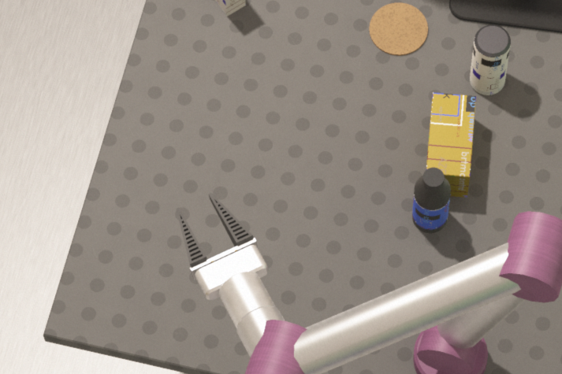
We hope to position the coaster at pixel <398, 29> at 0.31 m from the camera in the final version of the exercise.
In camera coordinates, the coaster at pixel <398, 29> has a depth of 3.53 m.
